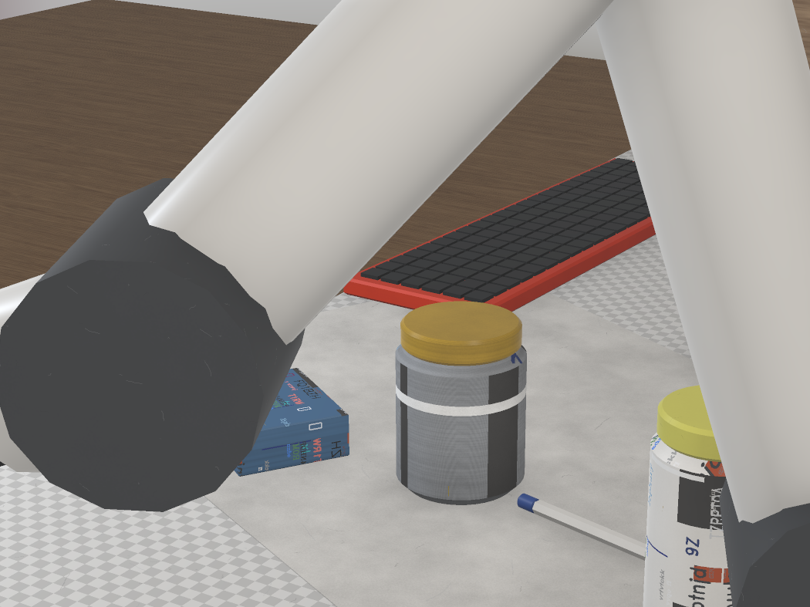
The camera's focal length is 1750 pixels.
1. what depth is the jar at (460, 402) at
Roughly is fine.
39 inches
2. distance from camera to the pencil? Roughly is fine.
38 inches
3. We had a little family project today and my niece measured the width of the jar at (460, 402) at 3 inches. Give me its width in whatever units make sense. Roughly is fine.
3 inches
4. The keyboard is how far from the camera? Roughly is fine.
57 inches
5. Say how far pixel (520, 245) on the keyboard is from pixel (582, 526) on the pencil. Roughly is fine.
19 inches
